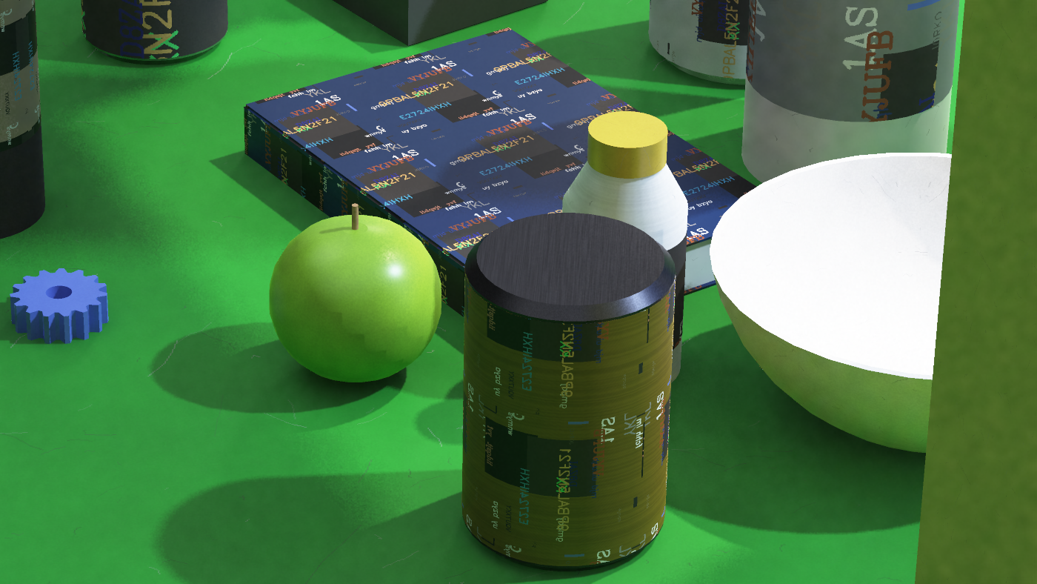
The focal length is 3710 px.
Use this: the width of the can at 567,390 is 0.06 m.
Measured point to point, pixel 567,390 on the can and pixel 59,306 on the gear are 0.22 m apart.
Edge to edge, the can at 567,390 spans 0.06 m.
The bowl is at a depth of 1.21 m.
